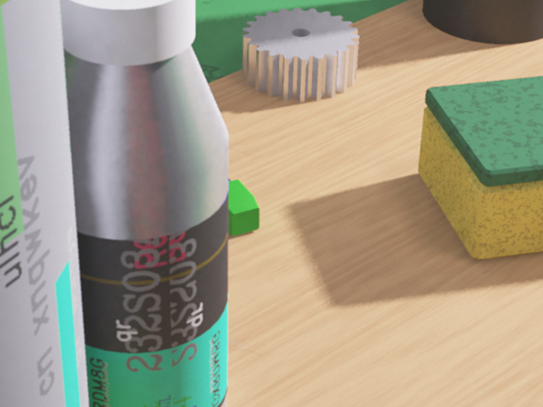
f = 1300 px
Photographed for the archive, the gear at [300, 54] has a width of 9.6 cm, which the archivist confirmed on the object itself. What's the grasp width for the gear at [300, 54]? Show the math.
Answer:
Real size = 9.6 cm (as stated)
So the width is 9.6 cm.
